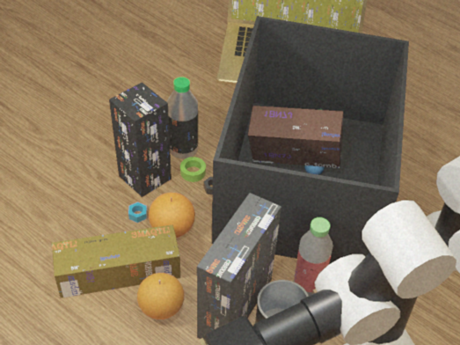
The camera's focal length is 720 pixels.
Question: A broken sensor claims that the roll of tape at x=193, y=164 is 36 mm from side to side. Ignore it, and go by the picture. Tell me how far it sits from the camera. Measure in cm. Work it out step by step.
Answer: Actual span ≈ 4.8 cm
Endpoints: (180, 169), (205, 169)
Span in the image = 205 - 180 = 25 px
Distance = focal length × actual span / span in the image = 720 × 4.8 / 25 = 138.2 cm
